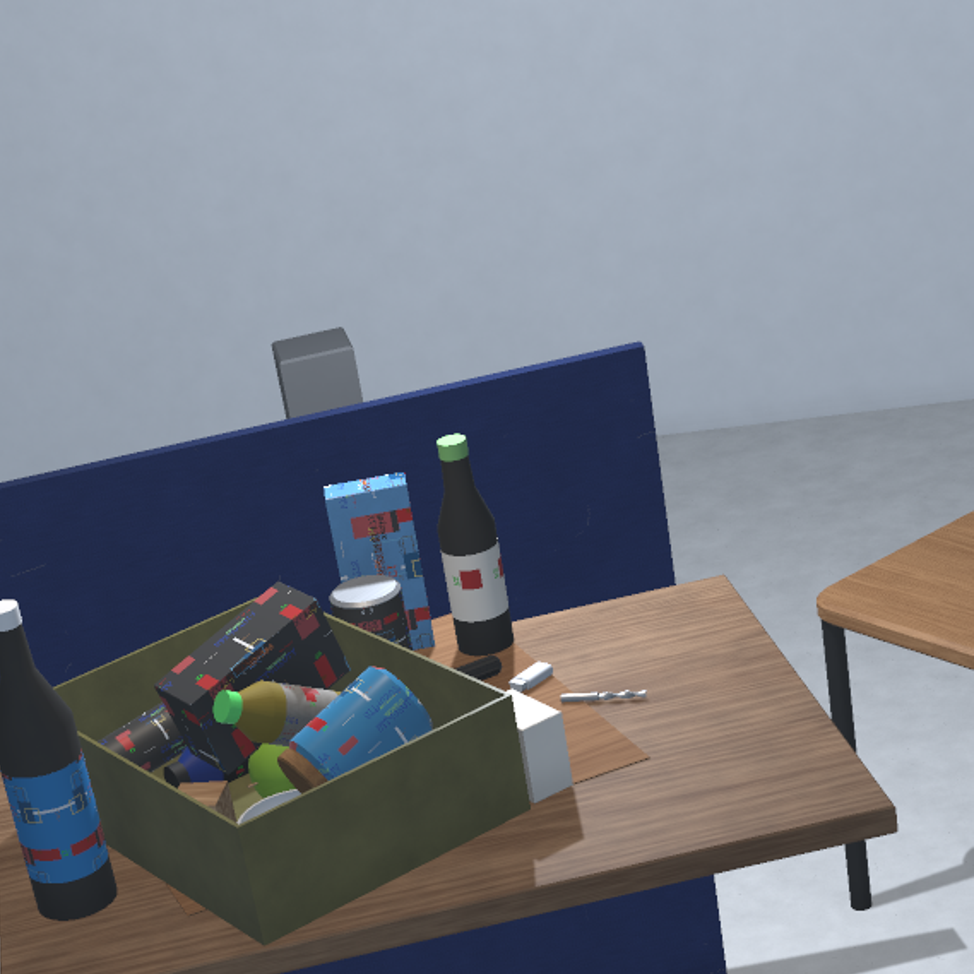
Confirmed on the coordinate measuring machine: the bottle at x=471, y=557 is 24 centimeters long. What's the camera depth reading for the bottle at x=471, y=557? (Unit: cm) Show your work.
Real size ≈ 24.0 cm (given)
Edge pixels: (450, 435), (487, 654)
Size in pixels = √((487 - 450)² + (654 - 435)²) = 222 px
Focal length ≈ 2560 px
Depth = focal length × real size / size in pixels = 2560 × 24.0 / 222 = 276.8 cm
